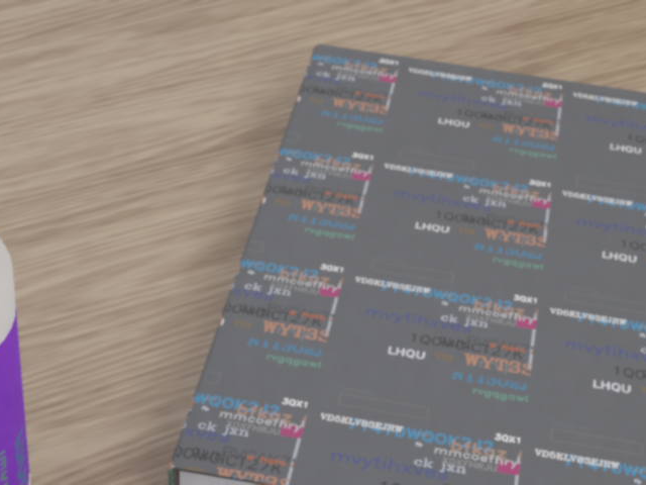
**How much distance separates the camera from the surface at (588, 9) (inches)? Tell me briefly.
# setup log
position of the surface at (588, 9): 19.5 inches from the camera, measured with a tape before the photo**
That's given as 19.5 inches.

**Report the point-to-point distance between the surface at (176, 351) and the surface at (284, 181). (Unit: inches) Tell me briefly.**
It comes to 2.2 inches.

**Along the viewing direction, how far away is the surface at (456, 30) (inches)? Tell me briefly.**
The camera is 18.9 inches from the surface at (456, 30).

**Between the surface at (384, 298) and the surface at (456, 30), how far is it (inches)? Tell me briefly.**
5.5 inches

